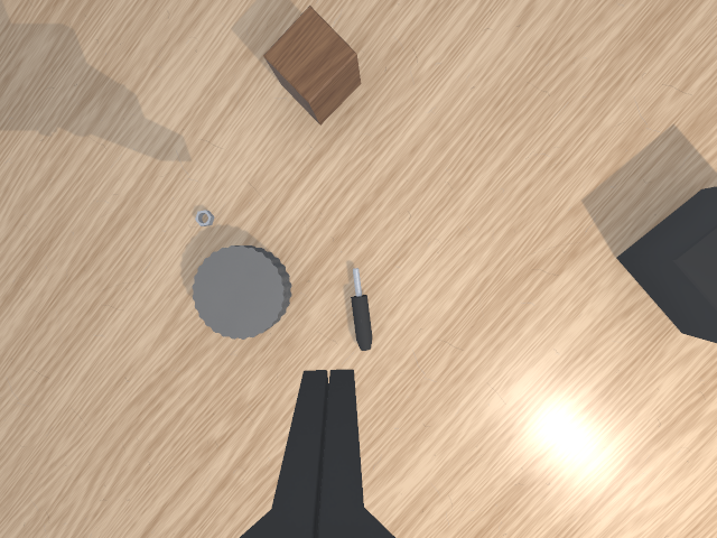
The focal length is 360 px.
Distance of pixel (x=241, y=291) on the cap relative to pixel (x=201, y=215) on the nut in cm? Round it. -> 6 centimetres
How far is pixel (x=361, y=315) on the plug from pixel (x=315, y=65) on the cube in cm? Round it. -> 14 centimetres
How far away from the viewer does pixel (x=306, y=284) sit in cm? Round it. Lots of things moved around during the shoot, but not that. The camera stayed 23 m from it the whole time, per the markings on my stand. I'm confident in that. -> It looks closer to 23 centimetres, so I'd double-check that 23 m.
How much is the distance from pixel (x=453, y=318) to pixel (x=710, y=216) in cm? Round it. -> 14 centimetres
